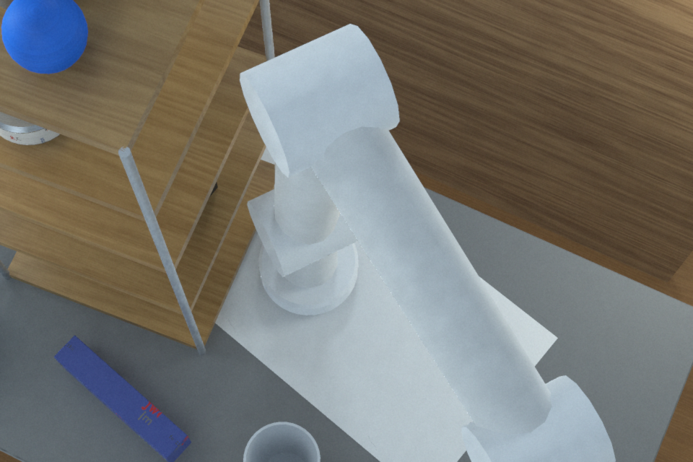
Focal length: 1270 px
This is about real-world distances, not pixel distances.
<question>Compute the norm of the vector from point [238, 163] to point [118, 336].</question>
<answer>28.2 cm.</answer>
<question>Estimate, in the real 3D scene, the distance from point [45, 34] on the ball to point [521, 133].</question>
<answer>127.4 cm.</answer>
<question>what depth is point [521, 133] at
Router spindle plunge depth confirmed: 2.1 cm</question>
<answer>213.9 cm.</answer>
